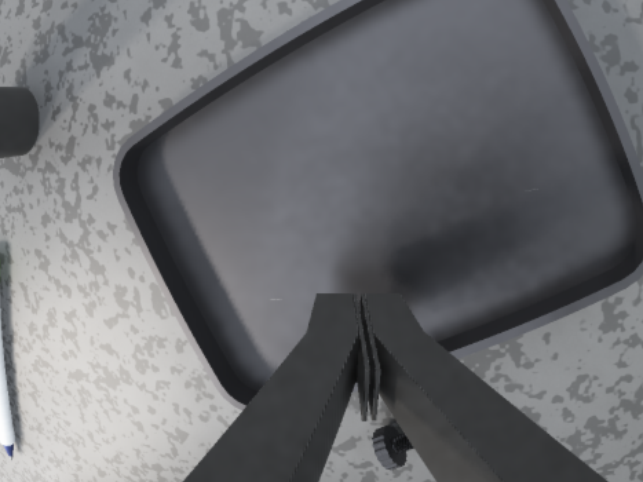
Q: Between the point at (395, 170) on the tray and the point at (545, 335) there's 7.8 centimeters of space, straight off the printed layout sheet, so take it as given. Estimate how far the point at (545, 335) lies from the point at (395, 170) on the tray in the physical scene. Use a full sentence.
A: The straight-line distance between the point at (395, 170) on the tray and the point at (545, 335) is 7.8 centimeters.
